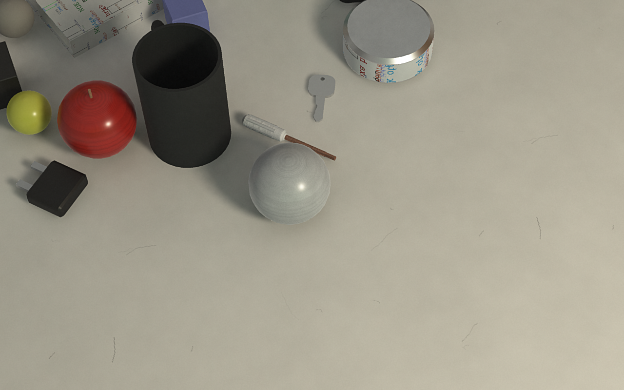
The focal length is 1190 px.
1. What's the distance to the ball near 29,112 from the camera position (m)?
About 1.056 m
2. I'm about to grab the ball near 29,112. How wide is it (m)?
About 0.039 m
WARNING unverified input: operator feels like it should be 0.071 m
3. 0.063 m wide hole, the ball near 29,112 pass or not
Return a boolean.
True
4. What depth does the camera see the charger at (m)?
About 1.036 m
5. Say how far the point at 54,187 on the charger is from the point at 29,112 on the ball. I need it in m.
About 0.075 m
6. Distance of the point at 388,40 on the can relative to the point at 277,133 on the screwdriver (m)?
About 0.136 m
